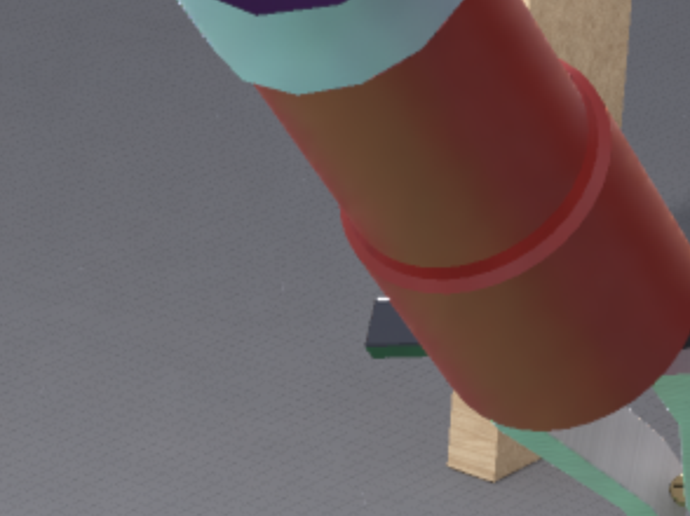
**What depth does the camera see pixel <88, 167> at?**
4.706 m

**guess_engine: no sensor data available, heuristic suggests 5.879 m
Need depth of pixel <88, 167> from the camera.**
4.706 m

